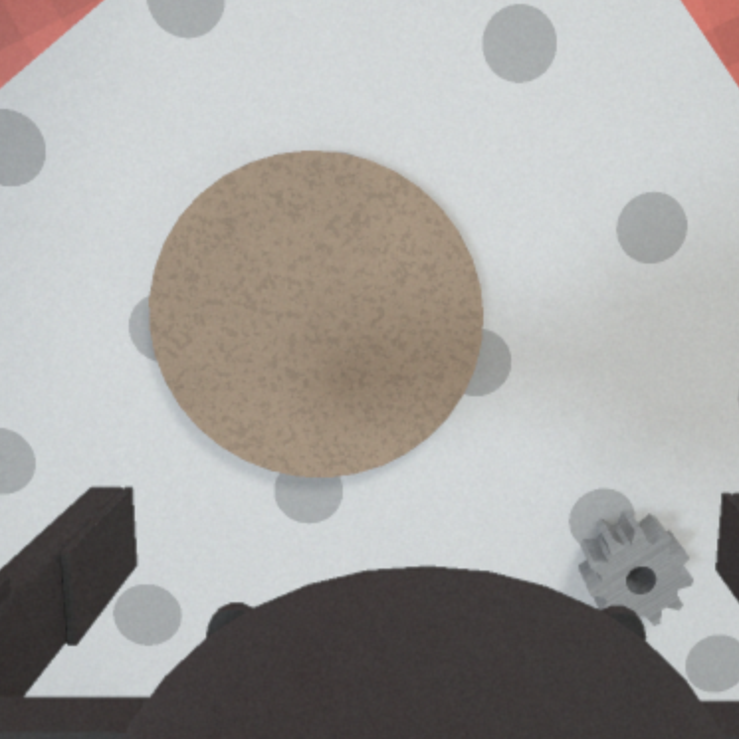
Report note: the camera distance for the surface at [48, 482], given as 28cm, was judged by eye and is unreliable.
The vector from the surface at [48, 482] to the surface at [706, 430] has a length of 18.4cm.
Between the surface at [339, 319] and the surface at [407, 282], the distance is 2cm.
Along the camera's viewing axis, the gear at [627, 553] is 21.2cm out.
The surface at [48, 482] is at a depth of 22.8cm.
